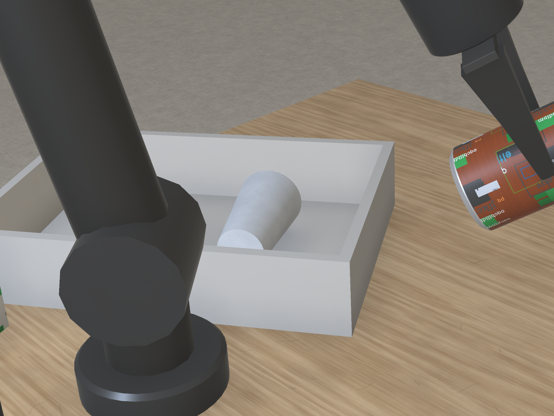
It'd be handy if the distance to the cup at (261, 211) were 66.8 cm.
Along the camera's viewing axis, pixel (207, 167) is 106.4 cm out.
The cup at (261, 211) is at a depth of 90.7 cm.
